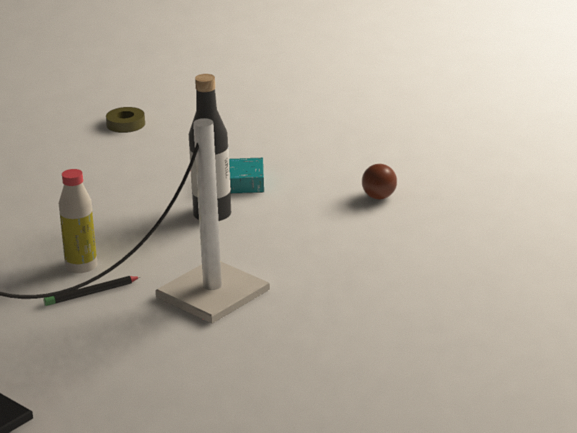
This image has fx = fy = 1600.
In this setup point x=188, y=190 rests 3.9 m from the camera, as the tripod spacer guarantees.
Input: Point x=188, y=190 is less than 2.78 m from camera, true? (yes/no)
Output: no
